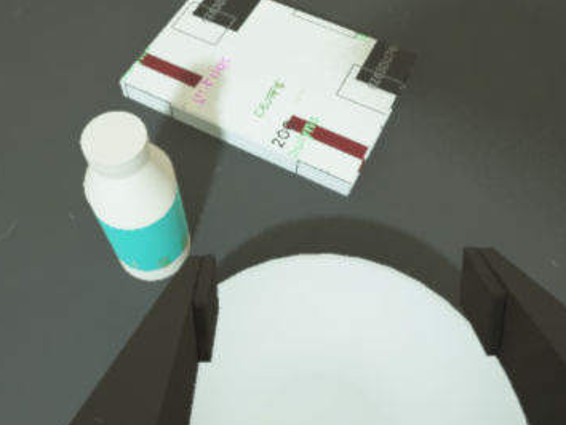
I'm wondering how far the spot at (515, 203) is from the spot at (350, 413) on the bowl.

Approx. 0.177 m.

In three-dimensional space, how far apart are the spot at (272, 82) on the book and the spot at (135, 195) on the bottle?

Approx. 0.173 m.

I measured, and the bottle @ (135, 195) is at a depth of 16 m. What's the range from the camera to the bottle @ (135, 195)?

That 16 m doesn't fit this picture. I'd estimate 0.285 m.

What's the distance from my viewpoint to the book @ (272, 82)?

Approx. 0.421 m.

